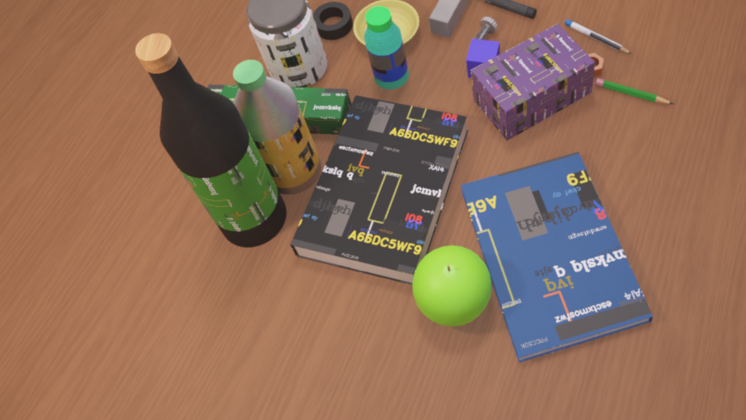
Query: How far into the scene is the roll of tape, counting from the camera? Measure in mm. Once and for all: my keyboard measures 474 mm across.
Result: 1079
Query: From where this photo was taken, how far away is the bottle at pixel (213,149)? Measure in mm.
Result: 744
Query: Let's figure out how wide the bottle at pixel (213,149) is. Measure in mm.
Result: 73
